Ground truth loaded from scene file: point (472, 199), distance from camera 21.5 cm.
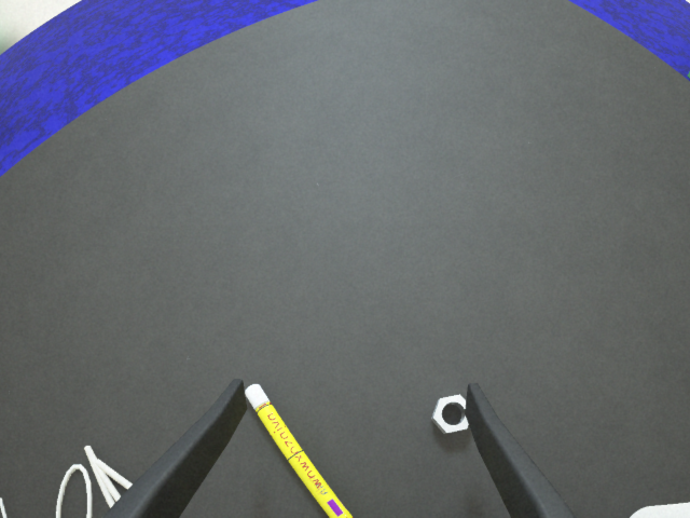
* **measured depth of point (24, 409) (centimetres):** 17.2
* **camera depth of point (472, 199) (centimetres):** 21.5
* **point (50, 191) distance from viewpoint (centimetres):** 25.5
